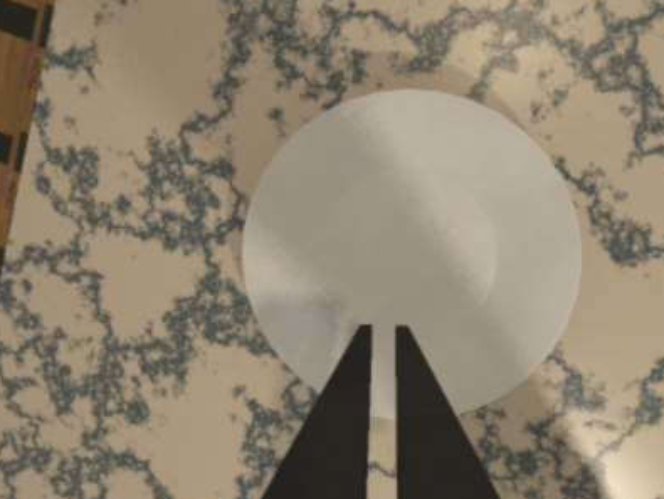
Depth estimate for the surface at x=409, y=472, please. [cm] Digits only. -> 8.9
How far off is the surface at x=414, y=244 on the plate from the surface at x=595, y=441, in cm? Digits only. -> 18.7
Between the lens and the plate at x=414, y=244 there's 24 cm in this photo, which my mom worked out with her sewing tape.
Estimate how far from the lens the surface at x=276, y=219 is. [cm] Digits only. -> 24.3
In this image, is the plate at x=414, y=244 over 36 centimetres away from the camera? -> nope
